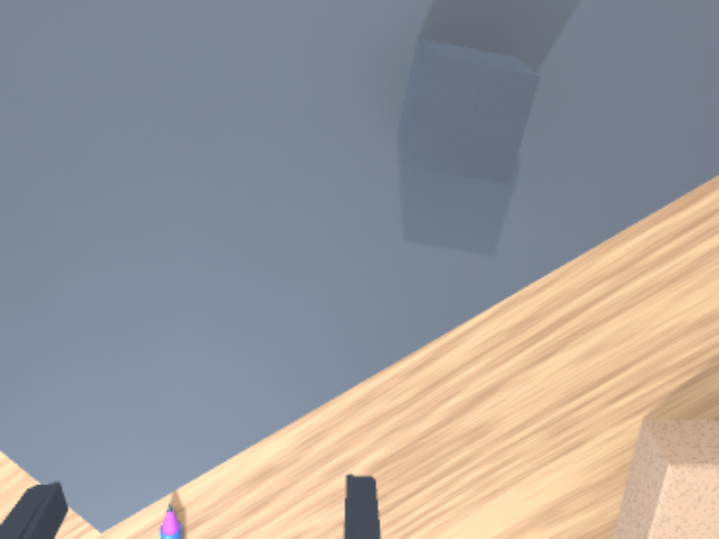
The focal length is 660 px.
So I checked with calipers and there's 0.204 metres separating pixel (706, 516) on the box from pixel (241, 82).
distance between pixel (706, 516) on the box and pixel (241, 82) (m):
0.204
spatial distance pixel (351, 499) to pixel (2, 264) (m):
0.141
